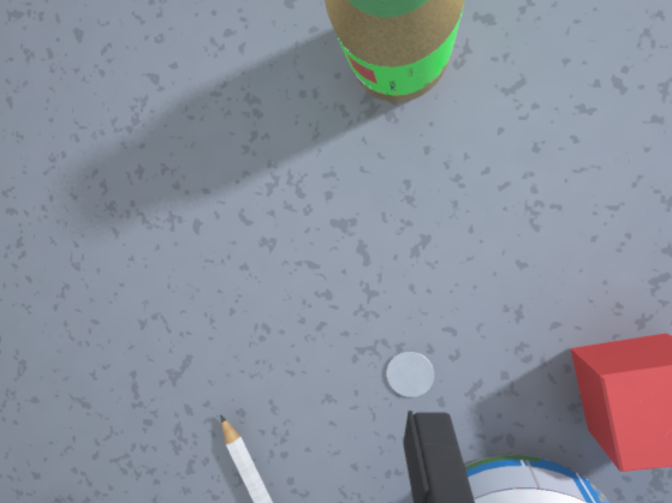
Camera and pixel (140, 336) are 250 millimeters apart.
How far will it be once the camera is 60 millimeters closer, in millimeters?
That would be 190 millimeters.

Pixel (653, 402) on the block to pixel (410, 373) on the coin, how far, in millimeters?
Measured point to point, pixel (653, 402) on the block and pixel (410, 373) on the coin are 90 millimeters apart.

